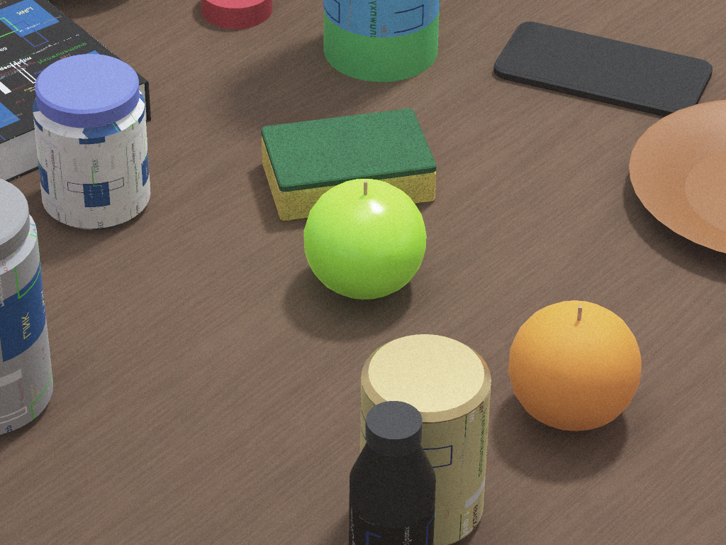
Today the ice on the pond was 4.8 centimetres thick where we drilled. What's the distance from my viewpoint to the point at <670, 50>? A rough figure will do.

About 172 centimetres.

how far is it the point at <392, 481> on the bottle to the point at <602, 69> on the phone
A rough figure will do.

About 58 centimetres.

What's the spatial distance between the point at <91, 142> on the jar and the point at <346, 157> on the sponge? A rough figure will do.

About 18 centimetres.

